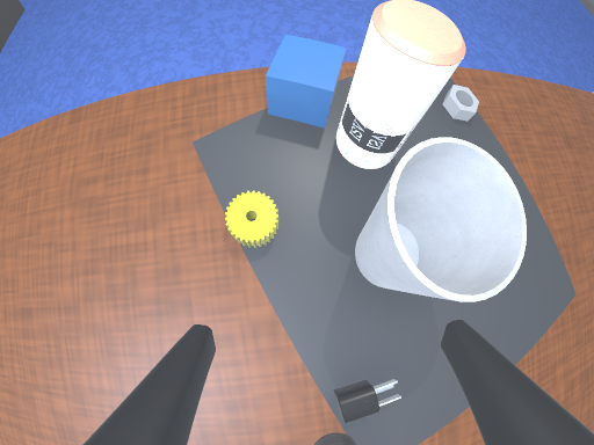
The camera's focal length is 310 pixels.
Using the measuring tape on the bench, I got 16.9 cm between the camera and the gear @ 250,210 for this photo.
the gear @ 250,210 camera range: 16.9 cm
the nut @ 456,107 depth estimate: 20.3 cm
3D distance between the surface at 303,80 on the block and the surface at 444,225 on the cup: 11.5 cm
